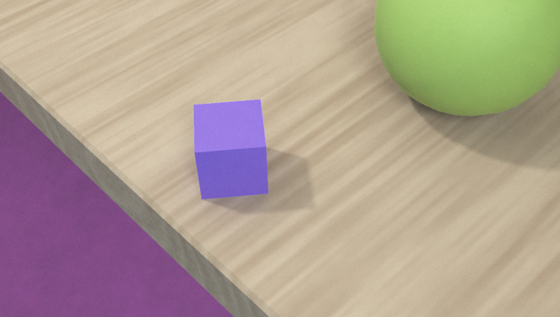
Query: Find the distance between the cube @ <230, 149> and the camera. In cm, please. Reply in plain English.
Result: The cube @ <230, 149> has a depth from the camera of 26.1 cm.
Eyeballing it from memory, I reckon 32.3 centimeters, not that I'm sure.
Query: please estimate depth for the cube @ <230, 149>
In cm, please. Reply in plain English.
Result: The camera sees the cube @ <230, 149> at a depth of 26.1 cm.
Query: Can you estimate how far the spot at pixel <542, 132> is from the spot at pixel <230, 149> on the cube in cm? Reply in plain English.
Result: As the crow flies, the spot at pixel <230, 149> on the cube to the spot at pixel <542, 132> is 13.7 cm.
